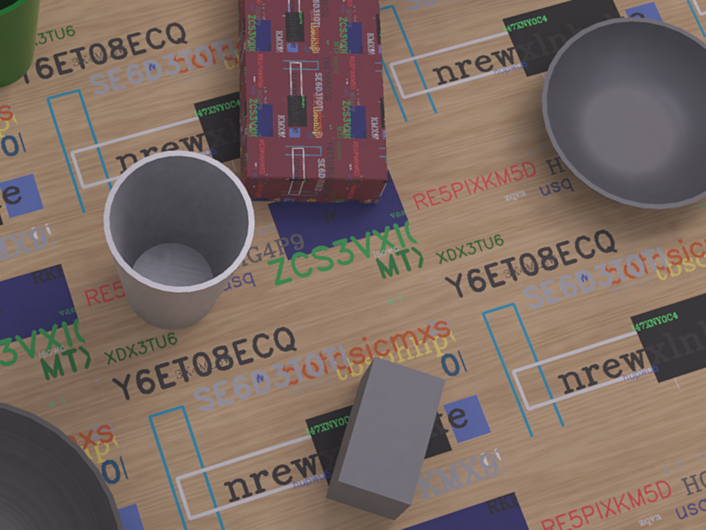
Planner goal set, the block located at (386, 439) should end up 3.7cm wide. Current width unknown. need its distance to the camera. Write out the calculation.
Actual size ≈ 4.6 cm
Edge pixels: (346, 427), (426, 450)
Size in the image = √((426 - 346)² + (450 - 427)²) = 83 px
Focal length ≈ 1530 px
Depth = focal length · actual size / size in the image = 1530 · 4.6 / 83 = 84.8 cm
